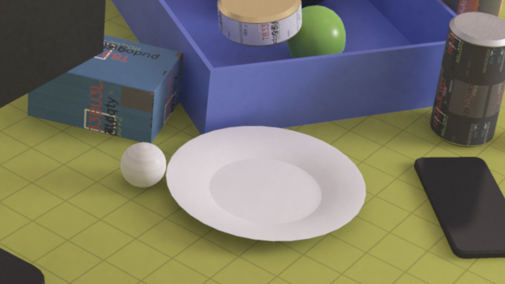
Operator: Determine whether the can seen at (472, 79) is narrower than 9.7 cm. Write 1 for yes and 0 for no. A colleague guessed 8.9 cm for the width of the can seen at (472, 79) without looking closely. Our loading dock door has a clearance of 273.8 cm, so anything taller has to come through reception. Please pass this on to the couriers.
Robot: 1.
